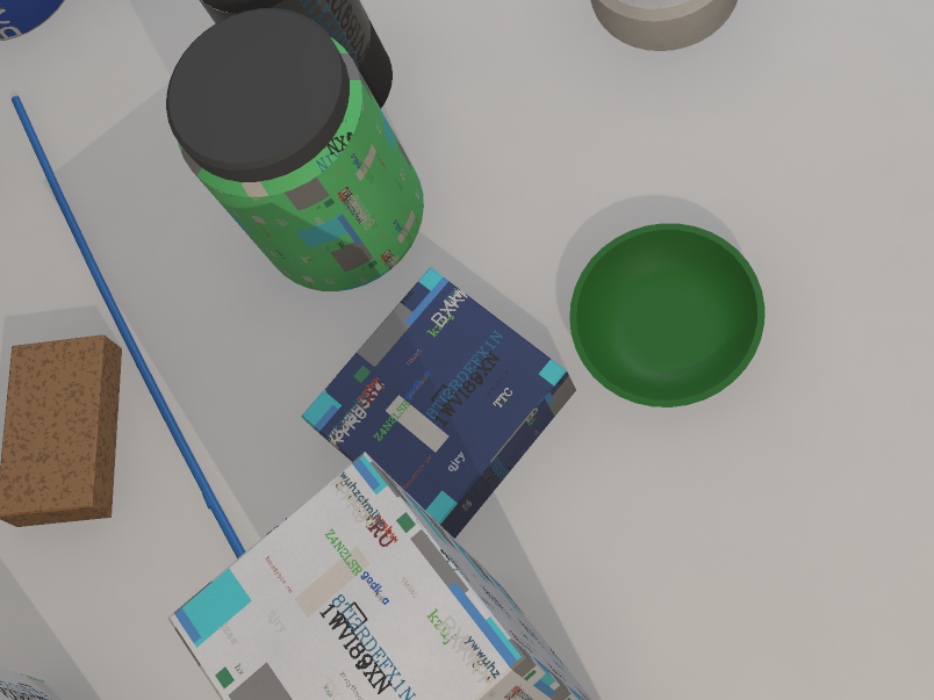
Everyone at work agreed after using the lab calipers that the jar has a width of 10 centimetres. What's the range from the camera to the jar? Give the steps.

Physical size = 10.0 cm, as given
Endpoints: (228, 210), (369, 88)
Apparent size = sqrt((369 - 228)**2 + (210 - 88)**2) = 186 px
Focal length ~ 1520 px
Depth = focal length * physical size / apparent size = 1520 * 10.0 / 186 = 81.7 cm
